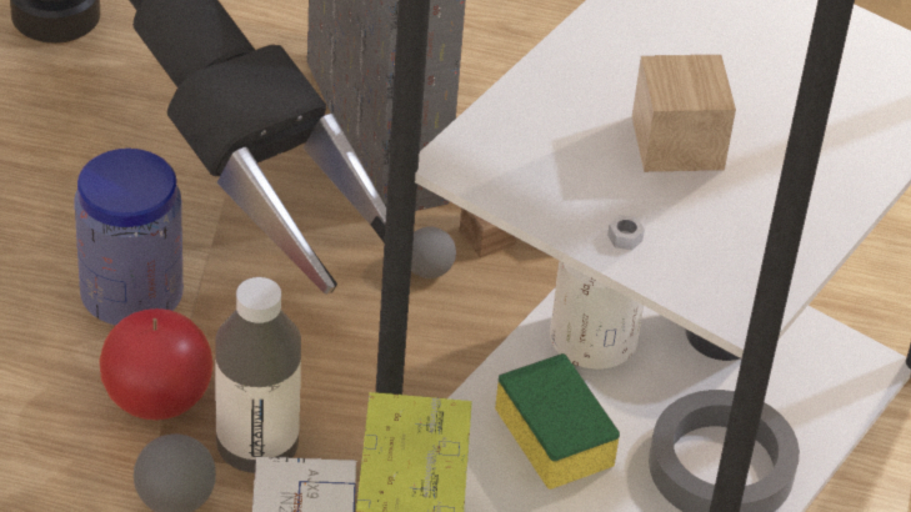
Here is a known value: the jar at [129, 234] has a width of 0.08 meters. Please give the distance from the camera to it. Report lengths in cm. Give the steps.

Physical span ≈ 8.0 cm (given)
Edge pixels: (76, 239), (181, 232)
Apparent span = √((181 - 76)² + (239 - 232)²) = 105 px
Focal length ≈ 2490 px
Depth = focal length × physical span / apparent span = 2490 × 8.0 / 105 = 189.7 cm
